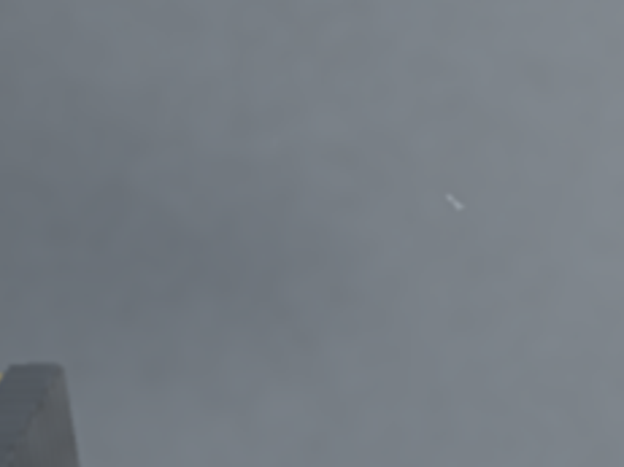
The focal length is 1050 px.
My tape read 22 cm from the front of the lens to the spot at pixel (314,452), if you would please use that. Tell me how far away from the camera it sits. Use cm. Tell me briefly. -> The spot at pixel (314,452) has a depth from the camera of 22 cm.
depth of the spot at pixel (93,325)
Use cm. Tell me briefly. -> The spot at pixel (93,325) sits 21.1 cm from the camera.
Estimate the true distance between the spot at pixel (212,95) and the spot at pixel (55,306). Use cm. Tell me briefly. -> The spot at pixel (212,95) and the spot at pixel (55,306) are 5.4 cm apart.
